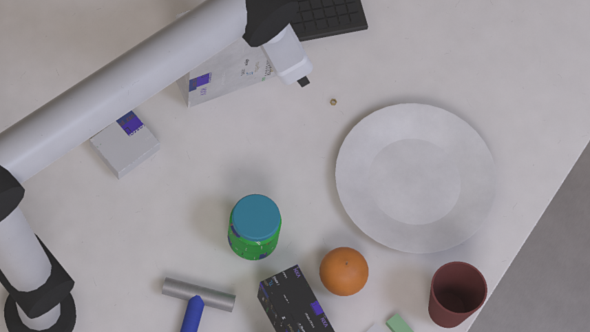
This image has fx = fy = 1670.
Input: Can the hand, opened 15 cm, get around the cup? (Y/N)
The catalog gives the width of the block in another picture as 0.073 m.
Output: Y
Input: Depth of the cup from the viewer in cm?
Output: 255 cm
